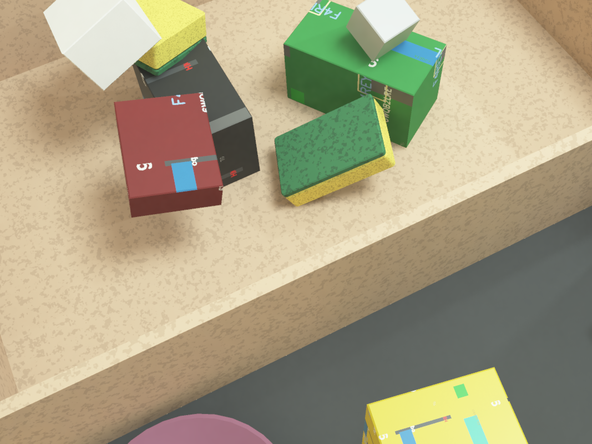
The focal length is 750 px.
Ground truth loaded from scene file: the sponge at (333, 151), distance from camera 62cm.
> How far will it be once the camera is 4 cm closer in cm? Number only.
58
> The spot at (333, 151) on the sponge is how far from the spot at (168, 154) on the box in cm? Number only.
14.4
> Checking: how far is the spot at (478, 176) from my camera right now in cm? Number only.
65.7
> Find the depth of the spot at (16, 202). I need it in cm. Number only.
66.4
